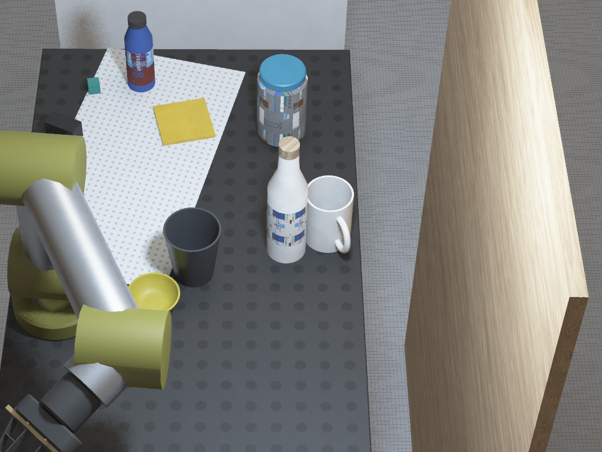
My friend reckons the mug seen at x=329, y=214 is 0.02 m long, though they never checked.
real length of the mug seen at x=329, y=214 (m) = 0.12
